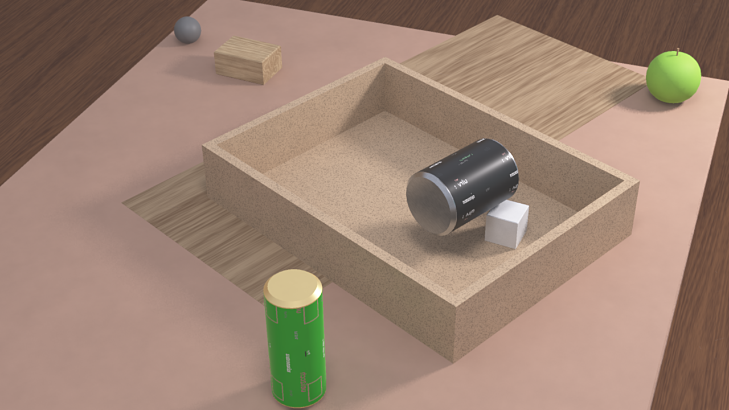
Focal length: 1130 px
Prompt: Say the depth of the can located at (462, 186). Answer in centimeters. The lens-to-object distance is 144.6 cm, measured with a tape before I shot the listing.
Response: 144.6 cm.

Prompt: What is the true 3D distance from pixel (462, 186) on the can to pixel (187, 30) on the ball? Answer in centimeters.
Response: 76.5 cm.

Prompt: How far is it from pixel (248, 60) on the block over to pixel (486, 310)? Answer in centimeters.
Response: 73.1 cm.

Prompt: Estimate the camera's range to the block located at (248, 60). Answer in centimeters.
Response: 189.6 cm.

